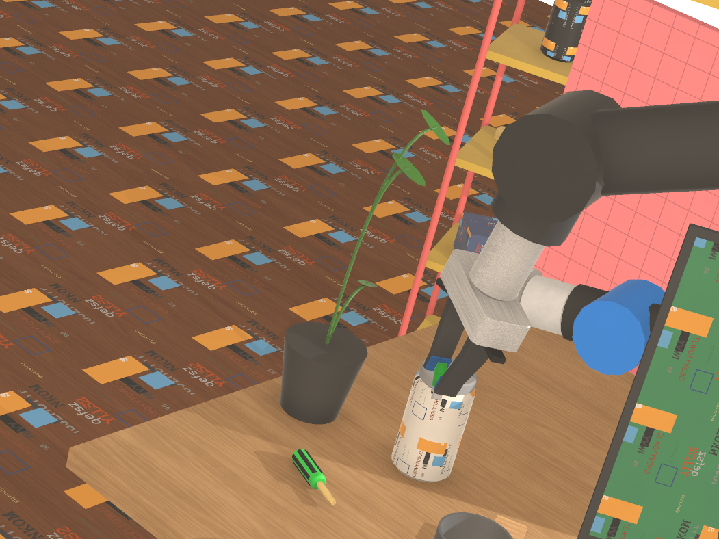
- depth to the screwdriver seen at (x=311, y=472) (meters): 2.01
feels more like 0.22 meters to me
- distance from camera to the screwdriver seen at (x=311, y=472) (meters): 2.01
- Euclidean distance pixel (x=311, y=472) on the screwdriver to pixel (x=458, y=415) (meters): 0.19
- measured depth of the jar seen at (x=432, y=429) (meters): 2.05
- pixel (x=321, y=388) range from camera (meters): 2.11
